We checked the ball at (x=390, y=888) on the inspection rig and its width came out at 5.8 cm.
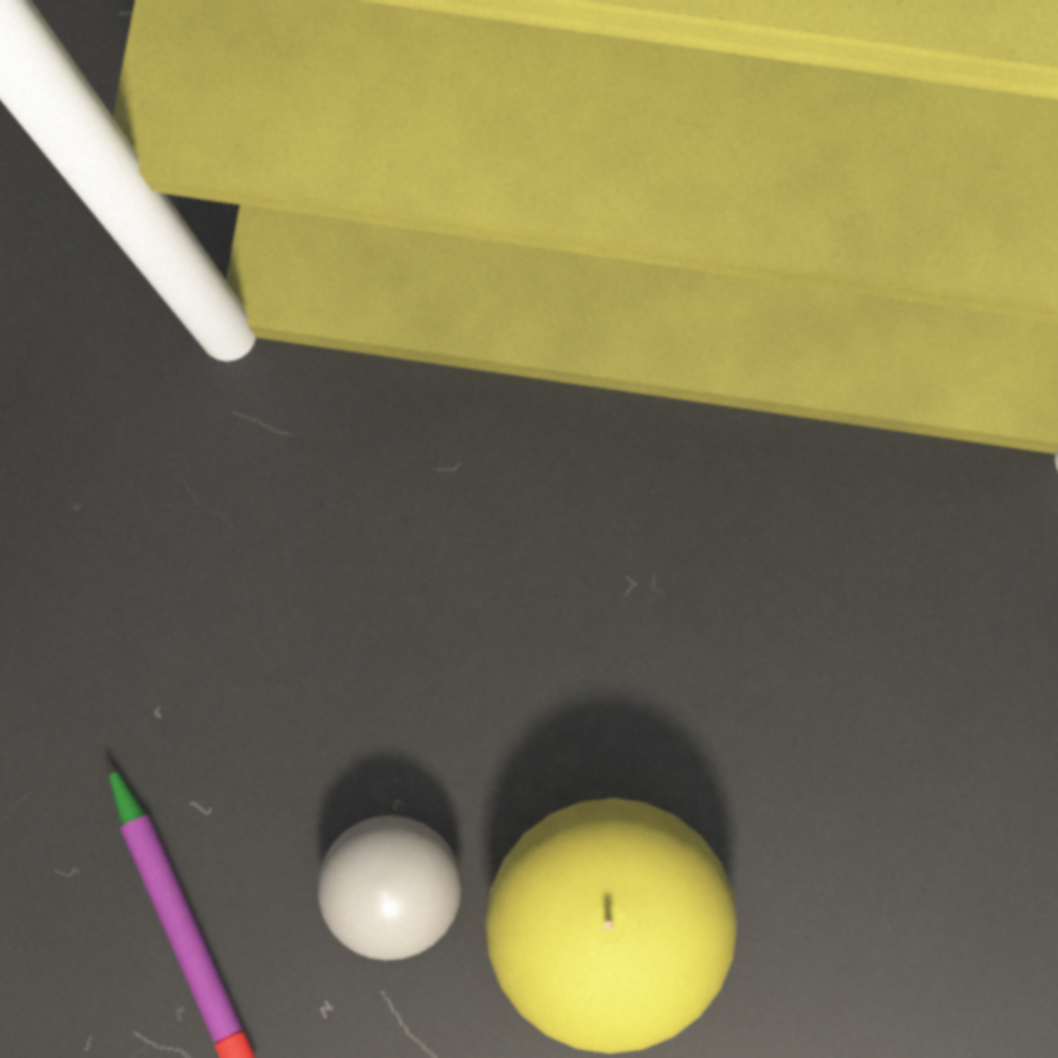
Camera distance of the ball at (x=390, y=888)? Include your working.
Actual size = 5.8 cm (from the question)
Edges: (318, 887), (460, 887)
Size in the image = 460 - 318 = 142 px
Focal length ≈ 2400 px
Distance = focal length × actual size / size in the image = 2400 × 5.8 / 142 = 98.0 cm
